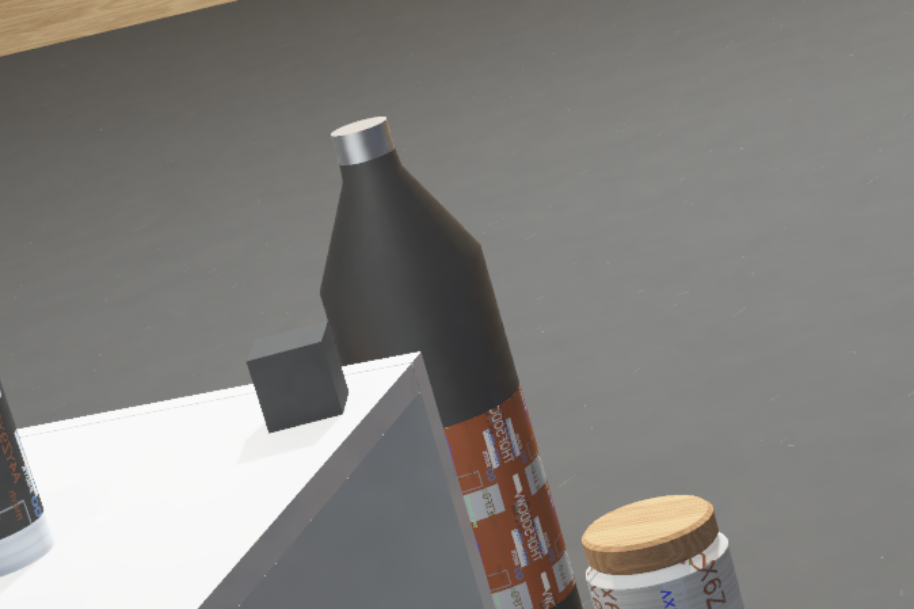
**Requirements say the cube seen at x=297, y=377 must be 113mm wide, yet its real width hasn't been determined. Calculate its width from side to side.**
~39mm

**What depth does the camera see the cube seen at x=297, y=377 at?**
~1190mm

